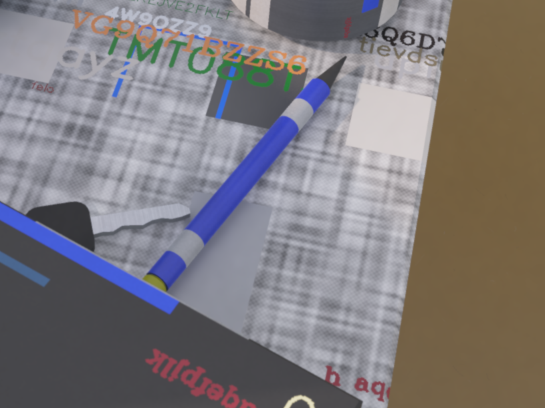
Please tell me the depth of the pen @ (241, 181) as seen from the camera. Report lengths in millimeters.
374
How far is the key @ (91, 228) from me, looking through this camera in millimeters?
365
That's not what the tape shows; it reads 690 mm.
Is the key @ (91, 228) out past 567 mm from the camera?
Yes
